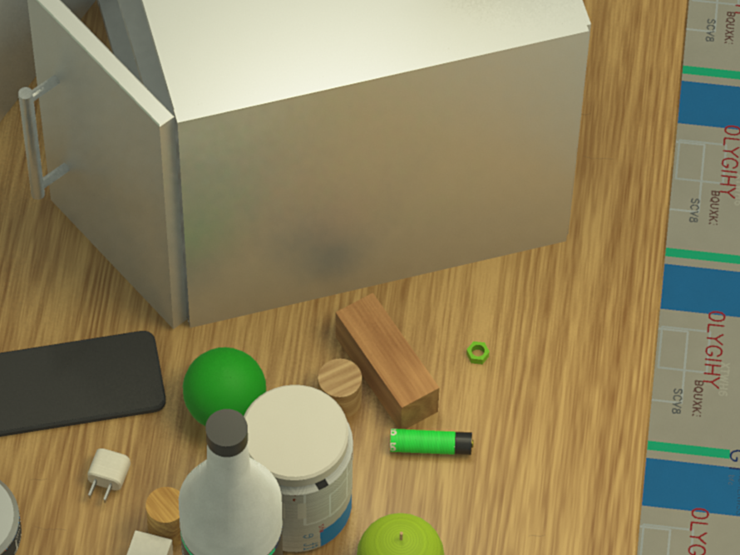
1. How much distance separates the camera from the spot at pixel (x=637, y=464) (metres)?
3.04 metres
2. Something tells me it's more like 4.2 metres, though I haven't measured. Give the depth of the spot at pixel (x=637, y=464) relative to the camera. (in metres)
3.04 metres
